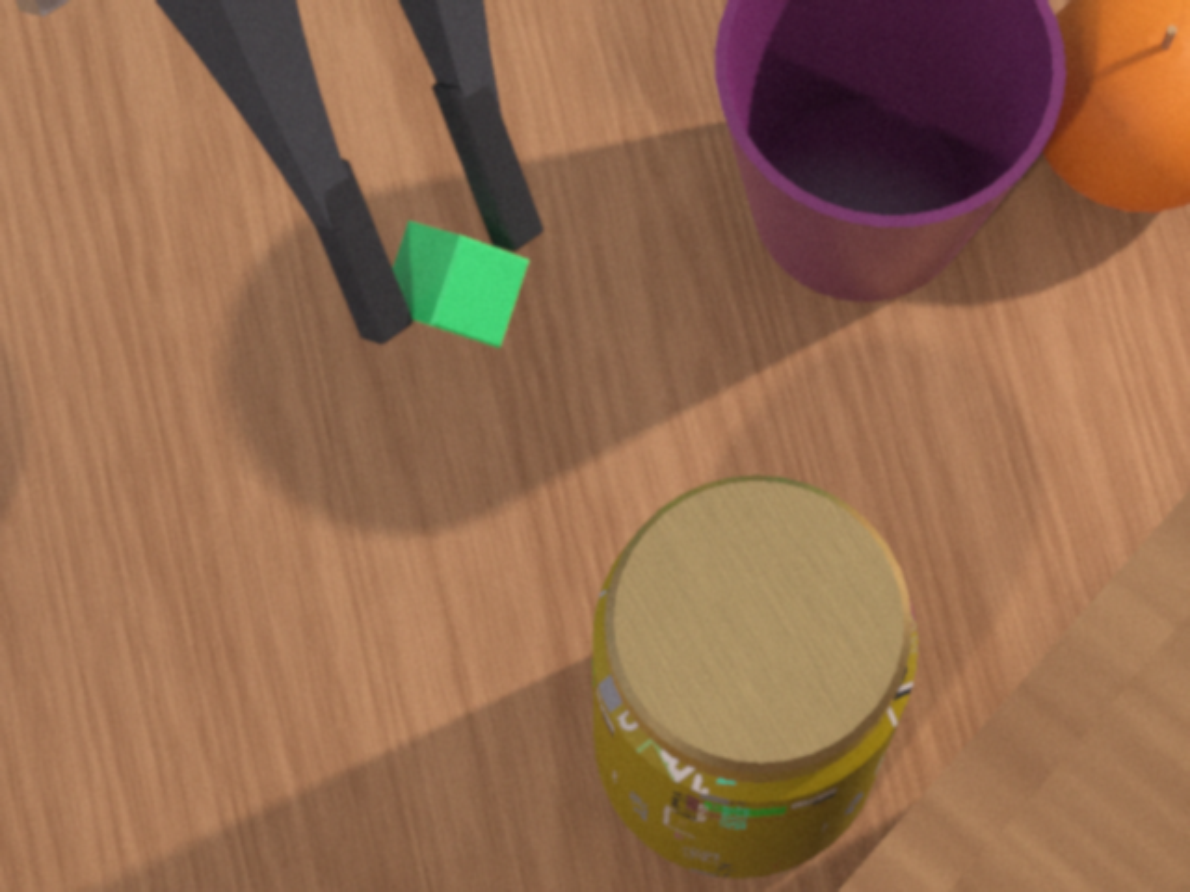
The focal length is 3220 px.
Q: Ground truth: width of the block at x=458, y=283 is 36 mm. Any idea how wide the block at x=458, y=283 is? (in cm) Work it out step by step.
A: Real span = 3.6 cm (as stated)
There's nothing to calculate: the width is 3.6 cm.
